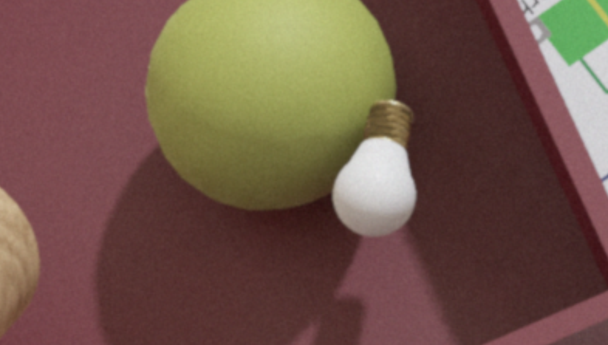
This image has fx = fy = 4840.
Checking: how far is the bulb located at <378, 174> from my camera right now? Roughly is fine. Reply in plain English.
About 1.4 metres from the camera.
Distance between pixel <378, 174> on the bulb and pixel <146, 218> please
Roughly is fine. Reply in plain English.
Roughly 0.1 metres.
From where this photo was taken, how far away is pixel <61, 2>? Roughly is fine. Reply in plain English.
Its depth is about 1.6 metres.
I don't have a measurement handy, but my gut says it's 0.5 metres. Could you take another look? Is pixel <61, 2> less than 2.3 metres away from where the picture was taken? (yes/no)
yes
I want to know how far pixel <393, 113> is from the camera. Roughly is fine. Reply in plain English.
Roughly 1.5 metres from the viewpoint.
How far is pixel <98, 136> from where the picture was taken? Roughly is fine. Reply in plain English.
Approximately 1.5 metres.
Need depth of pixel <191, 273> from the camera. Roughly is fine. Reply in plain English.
1.5 metres from the camera.
